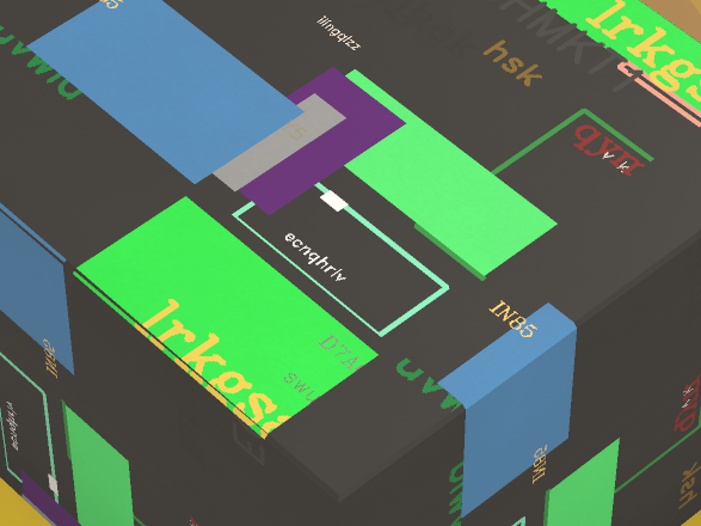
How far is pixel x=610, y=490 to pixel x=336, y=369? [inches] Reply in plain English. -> 3 in or so.
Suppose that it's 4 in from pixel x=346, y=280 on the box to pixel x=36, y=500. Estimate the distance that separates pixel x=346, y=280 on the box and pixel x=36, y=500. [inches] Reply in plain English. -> Straight line: 4 in.
